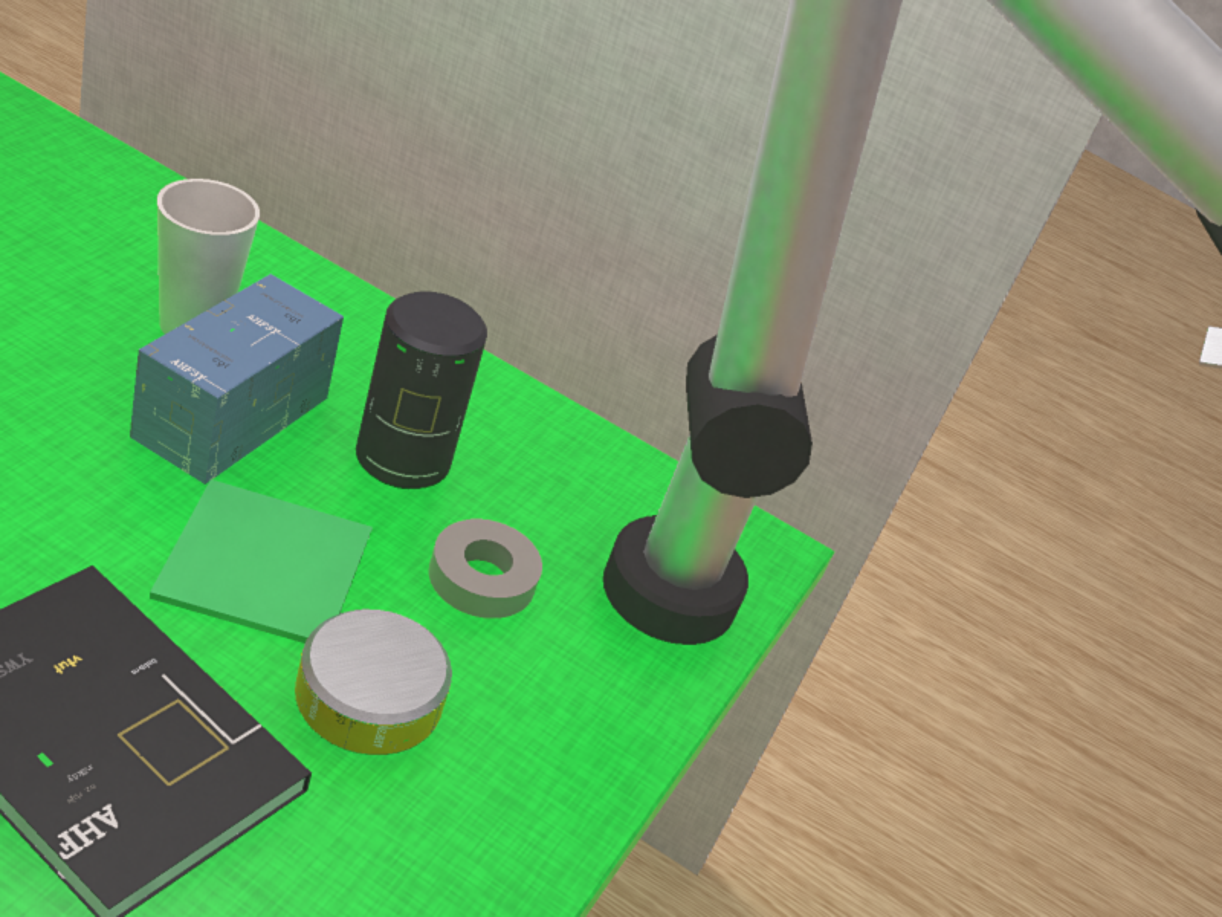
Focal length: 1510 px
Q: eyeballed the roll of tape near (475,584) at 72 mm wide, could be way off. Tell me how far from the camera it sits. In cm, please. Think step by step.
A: Actual size ≈ 6.8 cm
Endpoints: (434, 551), (537, 586)
Size in the image = √((537 - 434)² + (586 - 551)²) = 109 px
Distance from the camera = focal length · actual size / size in the image = 1510 · 6.8 / 109 = 94.2 cm
